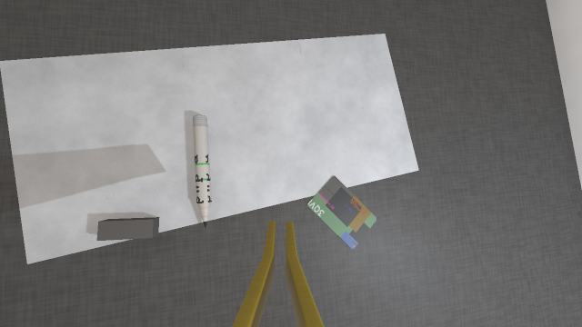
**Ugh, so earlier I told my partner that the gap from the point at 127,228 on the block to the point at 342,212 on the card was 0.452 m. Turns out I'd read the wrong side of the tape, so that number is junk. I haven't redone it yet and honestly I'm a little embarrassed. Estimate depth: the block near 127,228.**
0.217 m

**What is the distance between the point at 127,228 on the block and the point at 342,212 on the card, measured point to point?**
0.242 m

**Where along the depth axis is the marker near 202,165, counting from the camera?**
0.237 m

